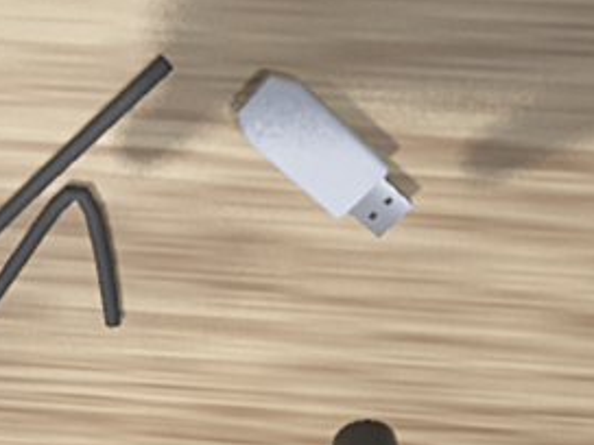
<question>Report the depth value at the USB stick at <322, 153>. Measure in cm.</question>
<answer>Depth: 19.2 cm.</answer>
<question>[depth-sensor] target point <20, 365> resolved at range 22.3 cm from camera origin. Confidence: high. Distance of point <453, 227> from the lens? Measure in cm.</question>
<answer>The camera is 21.2 cm from point <453, 227>.</answer>
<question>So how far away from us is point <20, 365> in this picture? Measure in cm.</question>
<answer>You said it's 22.3 cm.</answer>
